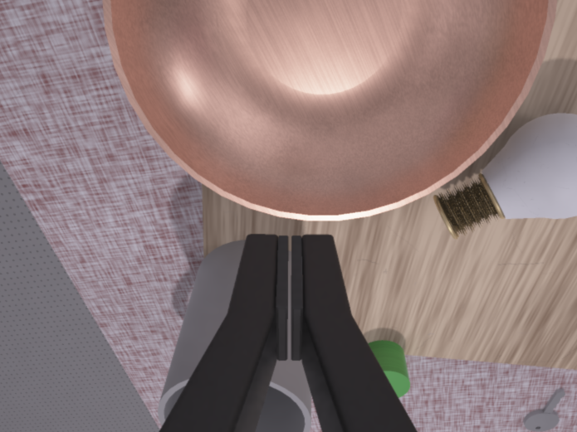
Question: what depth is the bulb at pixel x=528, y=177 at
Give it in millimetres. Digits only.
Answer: 210

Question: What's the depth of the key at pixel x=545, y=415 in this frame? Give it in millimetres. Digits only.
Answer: 375

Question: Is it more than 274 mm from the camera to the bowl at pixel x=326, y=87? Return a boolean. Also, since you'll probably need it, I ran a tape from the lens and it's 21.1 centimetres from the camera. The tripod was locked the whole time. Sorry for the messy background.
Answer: false

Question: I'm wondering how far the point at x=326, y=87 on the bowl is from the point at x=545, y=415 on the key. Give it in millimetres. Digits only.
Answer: 301

